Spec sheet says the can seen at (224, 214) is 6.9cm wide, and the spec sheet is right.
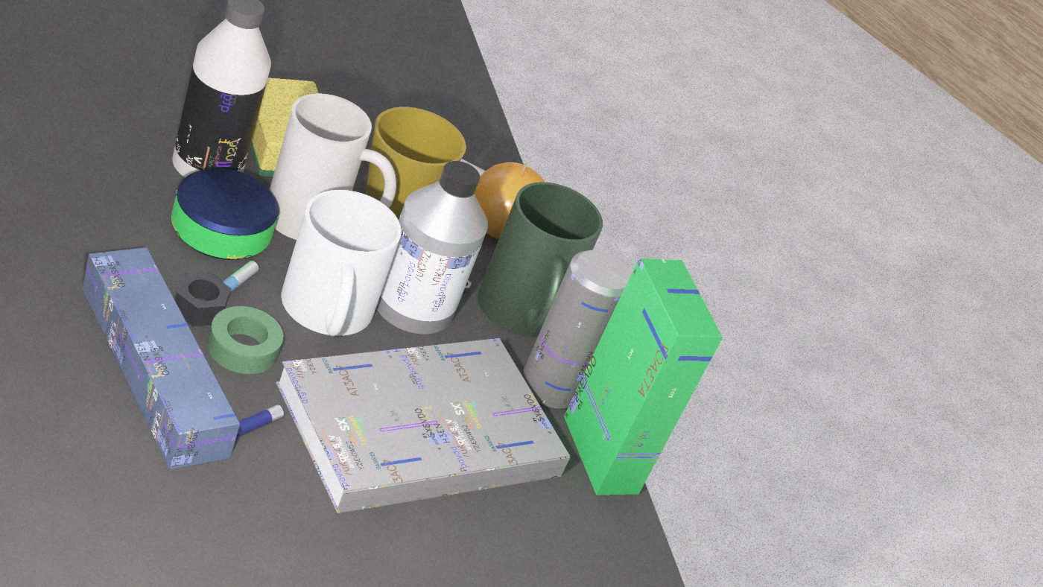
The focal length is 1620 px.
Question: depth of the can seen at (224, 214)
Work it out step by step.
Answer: Physical size ~ 6.9 cm, as given
Opposite edges: (174, 201), (274, 226)
Size in pixels = sqrt((274 - 174)**2 + (226 - 201)**2) = 103 px
Depth = focal length * physical size / size in pixels = 1620 * 6.9 / 103 = 108.5 cm
